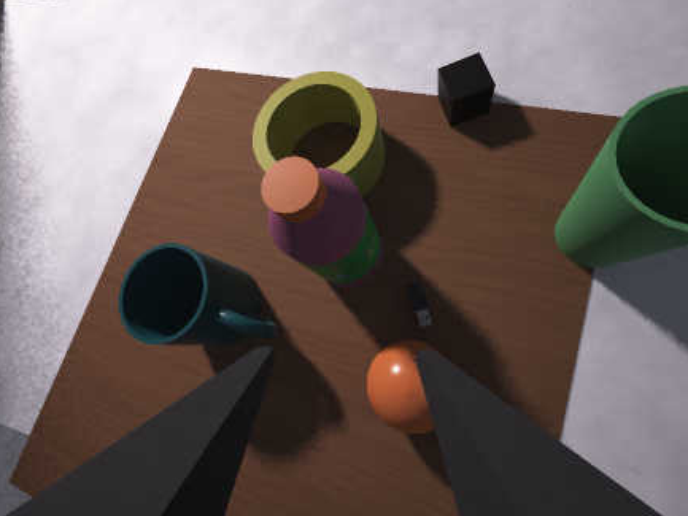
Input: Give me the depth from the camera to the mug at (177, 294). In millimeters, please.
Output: 287
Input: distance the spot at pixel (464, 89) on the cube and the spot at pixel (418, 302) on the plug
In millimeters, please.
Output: 163
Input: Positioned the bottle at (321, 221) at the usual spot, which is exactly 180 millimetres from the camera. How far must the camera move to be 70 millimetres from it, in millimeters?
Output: 110
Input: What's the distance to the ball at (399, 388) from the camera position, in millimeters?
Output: 195
